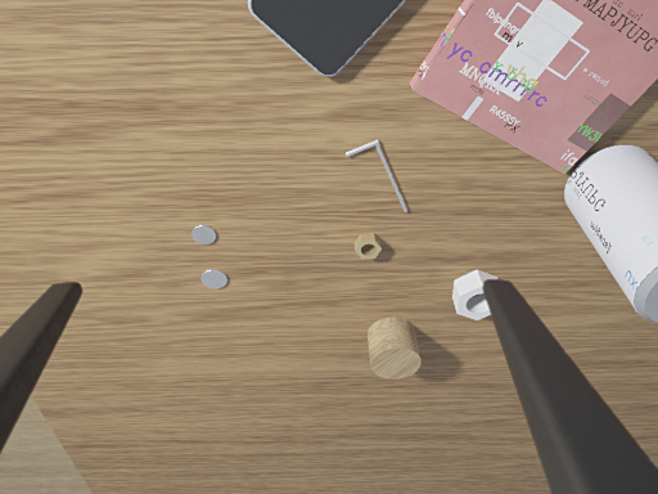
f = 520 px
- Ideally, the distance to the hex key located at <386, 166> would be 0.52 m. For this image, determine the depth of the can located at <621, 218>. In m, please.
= 0.332
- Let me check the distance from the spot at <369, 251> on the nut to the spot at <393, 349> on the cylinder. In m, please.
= 0.098
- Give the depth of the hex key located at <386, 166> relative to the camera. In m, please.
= 0.382
